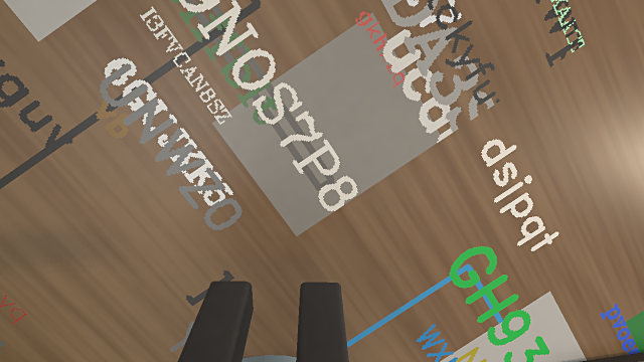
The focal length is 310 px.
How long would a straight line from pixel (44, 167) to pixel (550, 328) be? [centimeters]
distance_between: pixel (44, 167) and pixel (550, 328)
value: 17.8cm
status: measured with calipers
17.8 centimetres
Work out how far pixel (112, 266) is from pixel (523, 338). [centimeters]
about 14.6 centimetres
